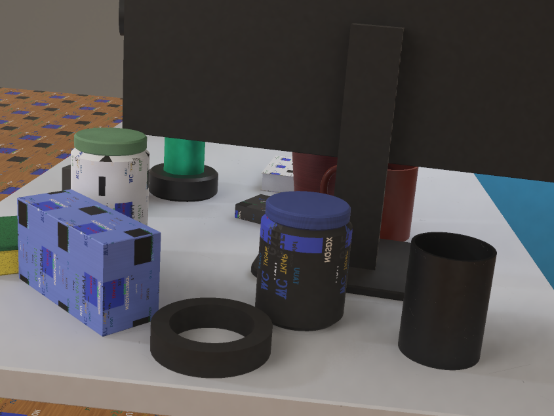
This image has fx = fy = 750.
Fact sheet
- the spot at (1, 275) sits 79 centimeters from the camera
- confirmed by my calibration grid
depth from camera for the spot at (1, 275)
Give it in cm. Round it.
79
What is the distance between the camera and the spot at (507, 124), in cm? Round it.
81
